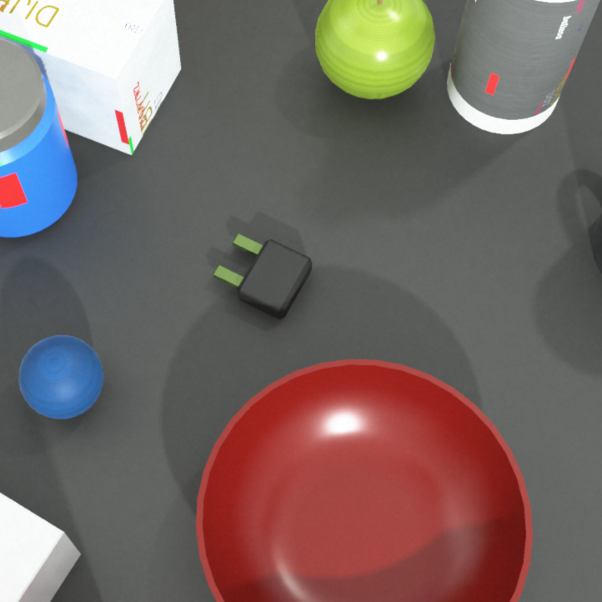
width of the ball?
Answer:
1.6 inches
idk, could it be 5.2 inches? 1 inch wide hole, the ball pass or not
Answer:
No
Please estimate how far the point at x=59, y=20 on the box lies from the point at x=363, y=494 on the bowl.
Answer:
11.7 inches
